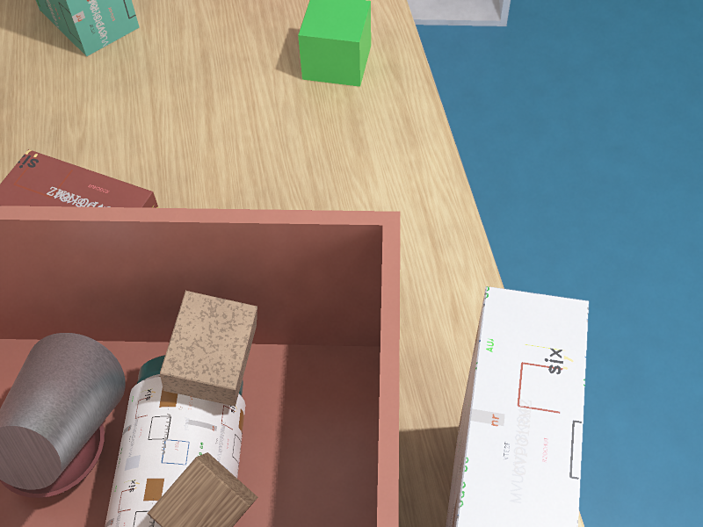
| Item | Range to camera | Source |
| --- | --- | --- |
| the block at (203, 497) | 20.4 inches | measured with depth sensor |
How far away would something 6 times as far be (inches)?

That comes to 122.4 inches.

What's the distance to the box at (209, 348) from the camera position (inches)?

It's 23 inches away.

